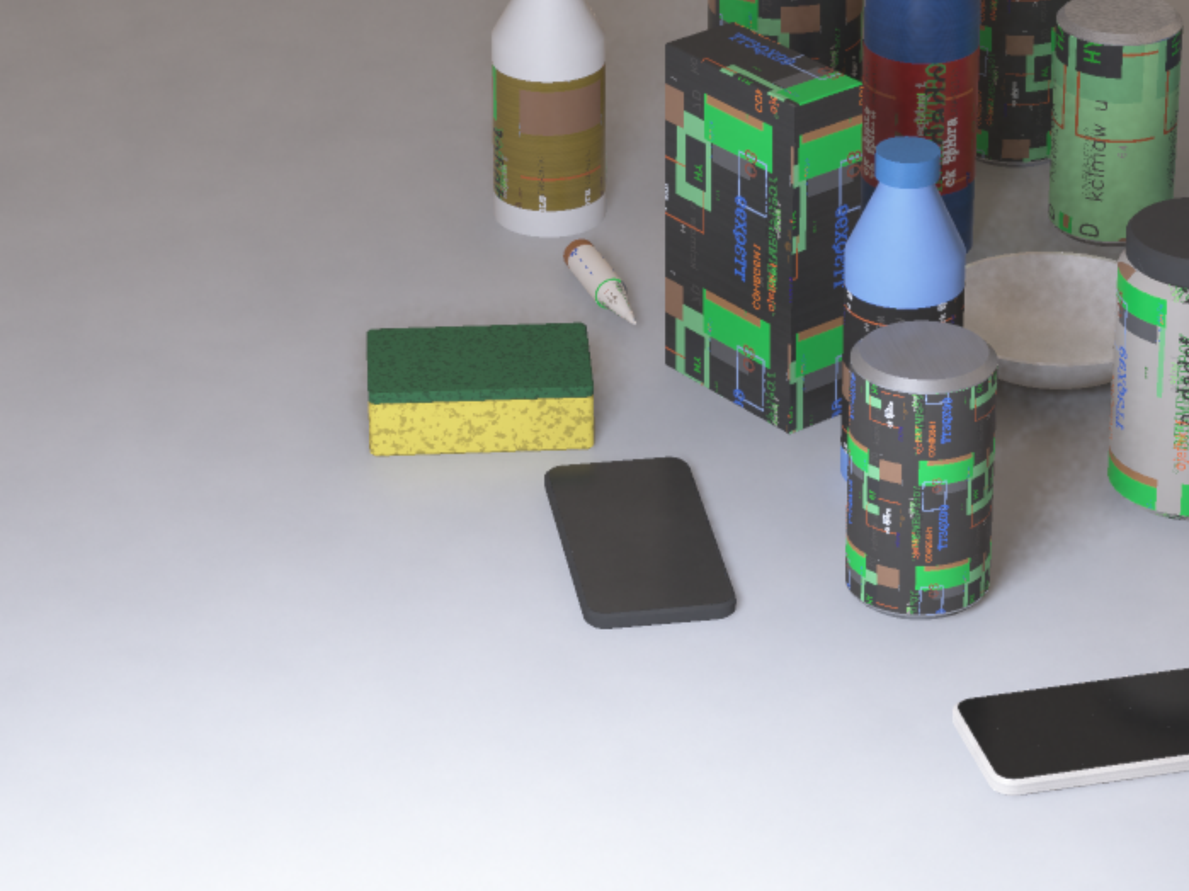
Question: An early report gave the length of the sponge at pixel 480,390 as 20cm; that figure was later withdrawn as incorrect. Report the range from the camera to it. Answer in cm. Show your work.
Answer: Physical size ≈ 10.7 cm
Endpoints: (367, 392), (592, 385)
Apparent size = √((592 − 367)² + (392 − 385)²) = 225 px
Focal length ≈ 4640 px
Depth = focal length × physical size ÷ apparent size = 4640 × 10.7 ÷ 225 = 220.7 cm
